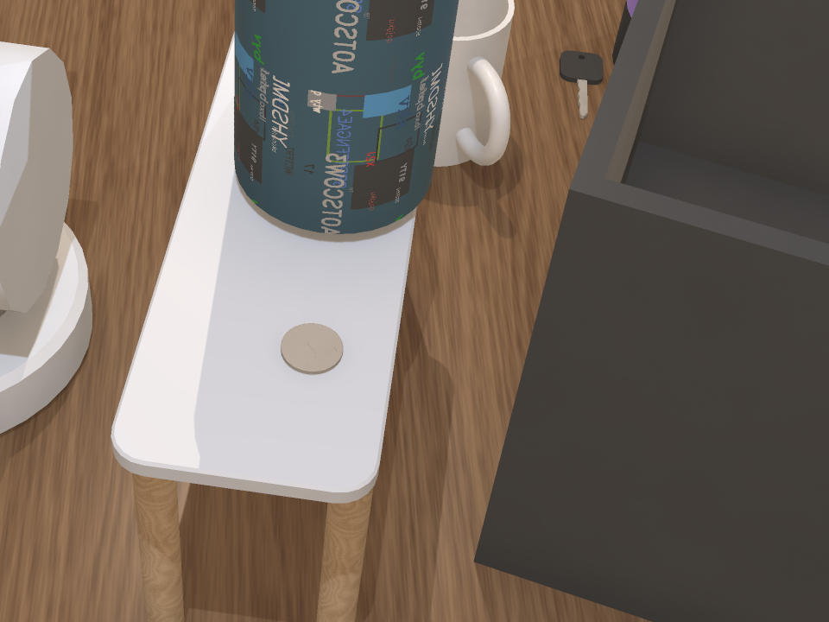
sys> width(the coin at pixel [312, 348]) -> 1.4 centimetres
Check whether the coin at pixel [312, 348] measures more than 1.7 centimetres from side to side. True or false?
false

